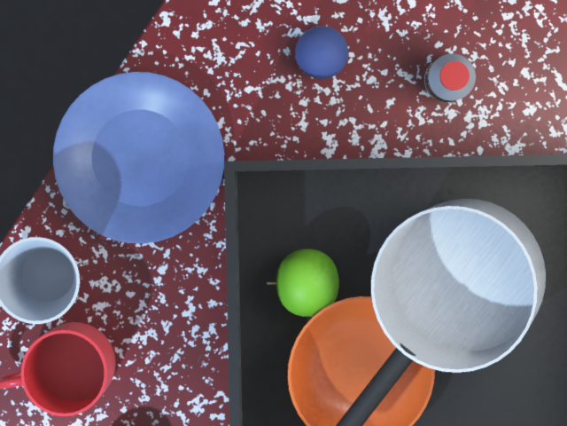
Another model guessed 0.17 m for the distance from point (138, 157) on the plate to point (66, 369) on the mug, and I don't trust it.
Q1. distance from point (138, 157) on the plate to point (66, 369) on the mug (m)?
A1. About 0.24 m

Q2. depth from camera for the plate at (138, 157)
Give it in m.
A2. About 2.23 m

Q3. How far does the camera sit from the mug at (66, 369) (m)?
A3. About 2.24 m

